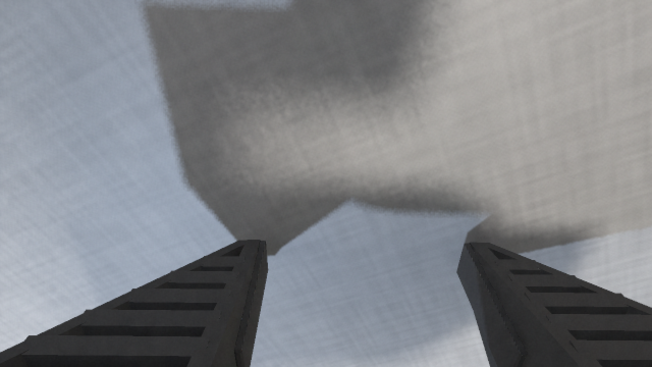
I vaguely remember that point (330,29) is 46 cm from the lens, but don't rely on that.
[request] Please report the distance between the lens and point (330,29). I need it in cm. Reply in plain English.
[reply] I'd estimate 6.2 cm.
